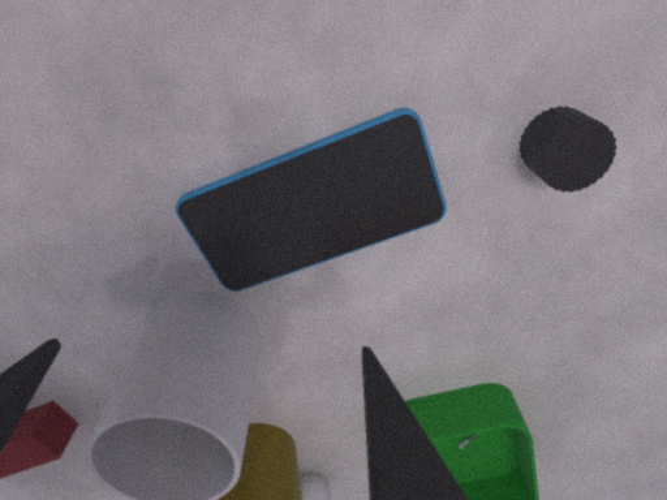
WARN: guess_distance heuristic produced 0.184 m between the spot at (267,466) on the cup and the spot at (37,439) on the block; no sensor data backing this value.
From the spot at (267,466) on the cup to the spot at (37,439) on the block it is 0.168 m.
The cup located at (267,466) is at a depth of 0.334 m.
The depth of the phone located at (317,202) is 0.264 m.
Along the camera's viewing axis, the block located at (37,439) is 0.33 m out.
